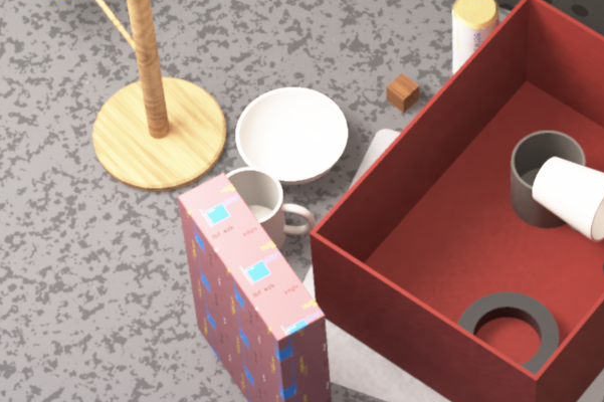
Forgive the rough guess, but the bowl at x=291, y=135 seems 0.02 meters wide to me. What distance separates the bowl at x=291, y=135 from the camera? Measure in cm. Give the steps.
Real size: about 12.2 cm
Endpoints: (246, 108), (337, 159)
Size in pixels = sqrt((337 - 246)^2 + (159 - 108)^2) = 104 px
Focal length: about 2830 px
Distance = focal length * real size / size in pixels = 2830 * 12.2 / 104 = 332.0 cm
